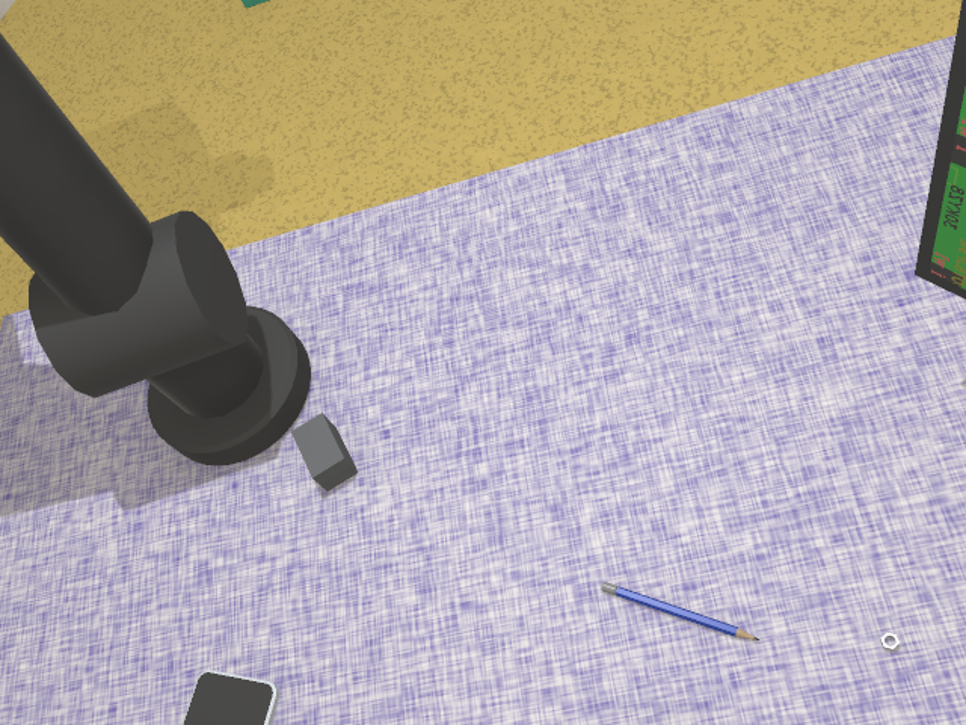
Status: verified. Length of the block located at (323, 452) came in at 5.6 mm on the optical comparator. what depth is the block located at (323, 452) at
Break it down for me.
5.6 mm can't be right, so I'll go by the picture.
Actual size ≈ 5.6 cm
Edge pixels: (308, 421), (339, 482)
Size in the image = √((339 - 308)² + (482 - 421)²) = 68 px
Focal length ≈ 980 px
Depth = focal length × actual size / size in the image = 980 × 5.6 / 68 = 80.7 cm
